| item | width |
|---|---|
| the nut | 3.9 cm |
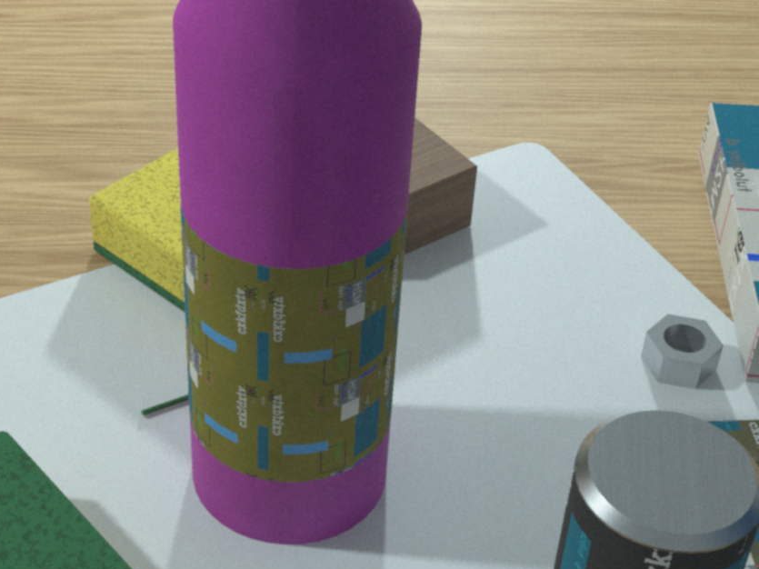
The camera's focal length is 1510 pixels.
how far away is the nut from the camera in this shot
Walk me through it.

Physical span = 3.9 cm (your figure)
Edge pixels: (644, 344), (719, 358)
Apparent span = sqrt((719 - 644)^2 + (358 - 344)^2) = 76 px
Depth = focal length * physical span / apparent span = 1510 * 3.9 / 76 = 77.5 cm
